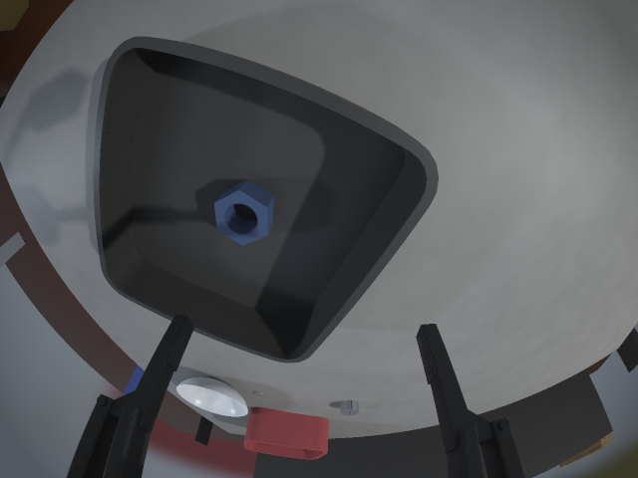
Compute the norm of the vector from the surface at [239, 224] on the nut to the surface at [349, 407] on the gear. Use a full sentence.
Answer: The vector from the surface at [239, 224] on the nut to the surface at [349, 407] on the gear has a length of 351 mm.
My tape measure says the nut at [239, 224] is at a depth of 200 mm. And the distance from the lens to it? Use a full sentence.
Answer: The camera sees the nut at [239, 224] at a depth of 200 mm.
